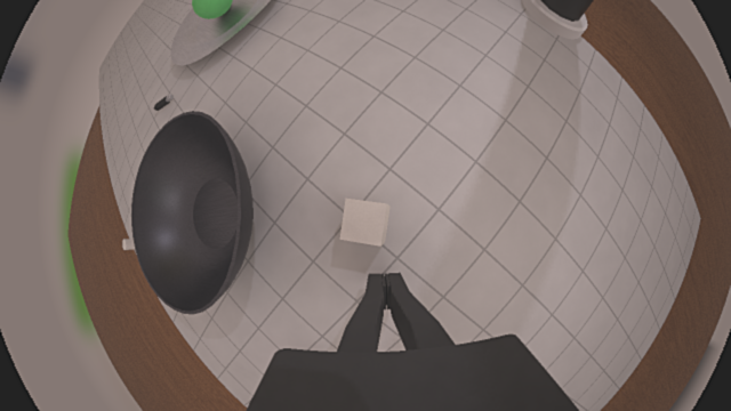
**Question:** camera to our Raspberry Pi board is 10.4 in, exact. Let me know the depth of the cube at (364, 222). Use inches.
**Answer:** 6.4

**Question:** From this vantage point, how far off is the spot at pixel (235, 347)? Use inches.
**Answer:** 8.3

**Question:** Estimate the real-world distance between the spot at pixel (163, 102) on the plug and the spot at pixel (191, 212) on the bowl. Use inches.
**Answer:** 7.6

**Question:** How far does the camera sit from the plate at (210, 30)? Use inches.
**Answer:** 9.7

